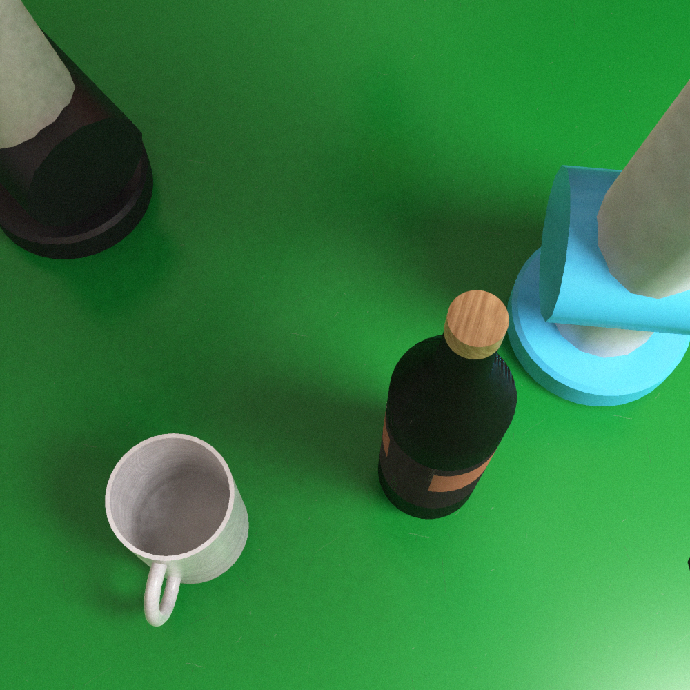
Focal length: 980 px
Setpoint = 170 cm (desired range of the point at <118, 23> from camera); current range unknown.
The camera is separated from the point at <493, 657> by 71 cm.
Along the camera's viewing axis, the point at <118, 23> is 91 cm out.
